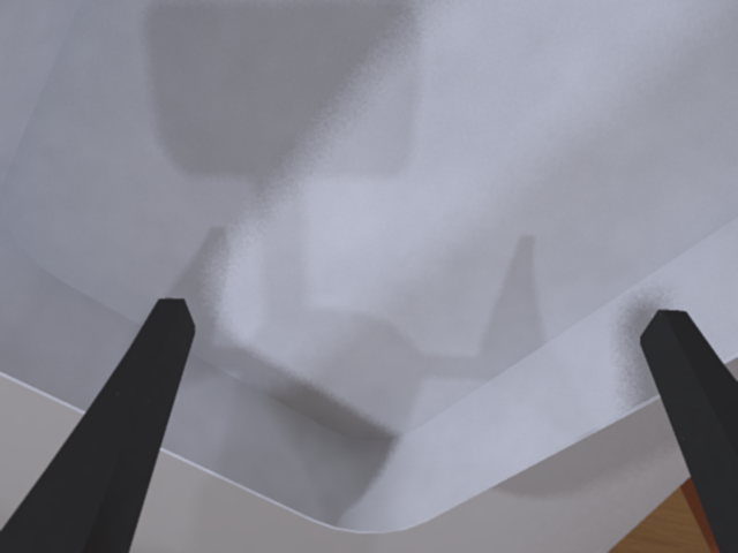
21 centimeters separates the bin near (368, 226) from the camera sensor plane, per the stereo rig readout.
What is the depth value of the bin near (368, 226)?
21 centimeters.
